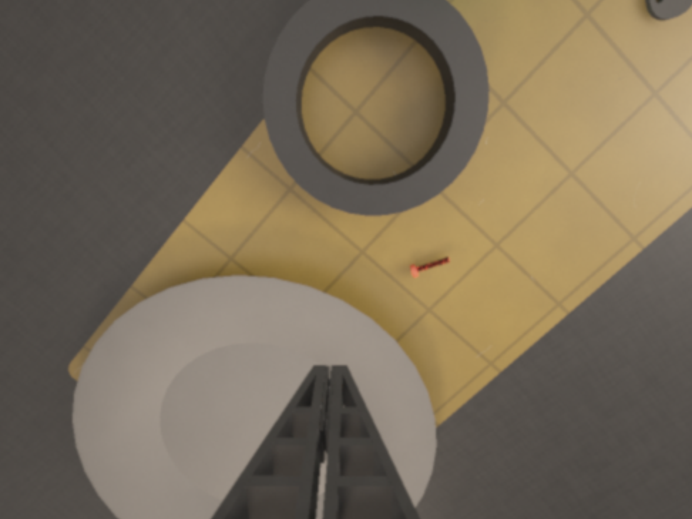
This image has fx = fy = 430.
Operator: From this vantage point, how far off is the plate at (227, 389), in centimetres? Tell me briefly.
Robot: That's 27.5 cm.
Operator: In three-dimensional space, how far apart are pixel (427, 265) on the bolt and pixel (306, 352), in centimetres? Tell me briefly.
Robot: Roughly 9.2 cm.
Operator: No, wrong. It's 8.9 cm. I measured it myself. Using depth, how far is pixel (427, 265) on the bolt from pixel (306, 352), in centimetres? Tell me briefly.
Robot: I get 8.9 cm.
